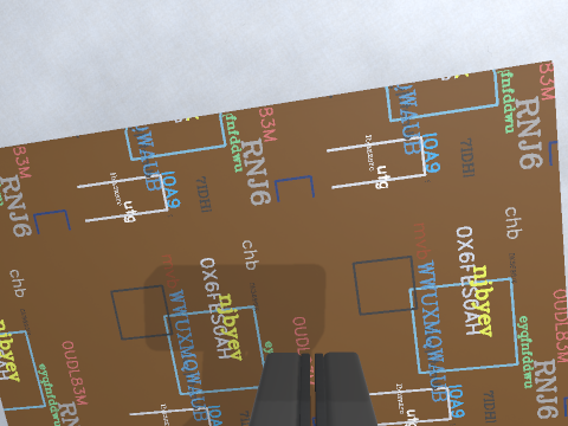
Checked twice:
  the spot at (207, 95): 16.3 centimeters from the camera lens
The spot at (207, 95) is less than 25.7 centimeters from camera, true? Yes.
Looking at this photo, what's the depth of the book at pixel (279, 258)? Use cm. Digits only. 15.3
